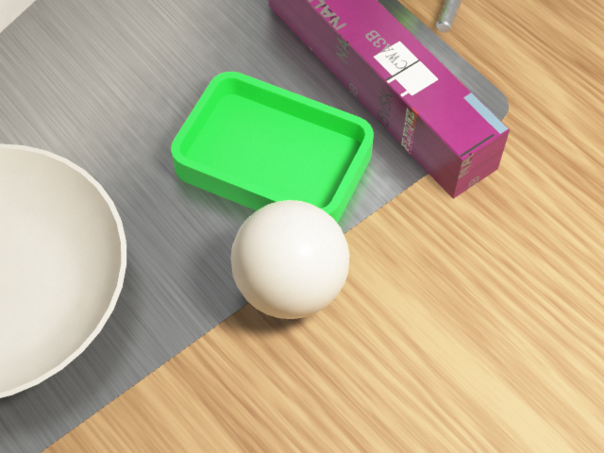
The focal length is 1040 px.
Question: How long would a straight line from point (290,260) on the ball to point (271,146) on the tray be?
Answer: about 12.9 cm

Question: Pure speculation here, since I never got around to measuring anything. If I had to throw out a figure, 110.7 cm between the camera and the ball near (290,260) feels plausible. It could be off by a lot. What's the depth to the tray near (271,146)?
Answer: about 66.3 cm

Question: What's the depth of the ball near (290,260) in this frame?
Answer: about 55.4 cm

